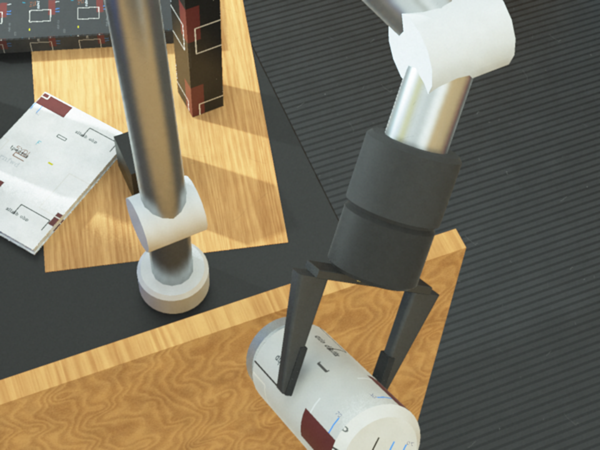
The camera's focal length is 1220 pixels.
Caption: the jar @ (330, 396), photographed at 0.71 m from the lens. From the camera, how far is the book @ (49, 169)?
The depth is 1.202 m.
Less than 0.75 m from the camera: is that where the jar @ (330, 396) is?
yes
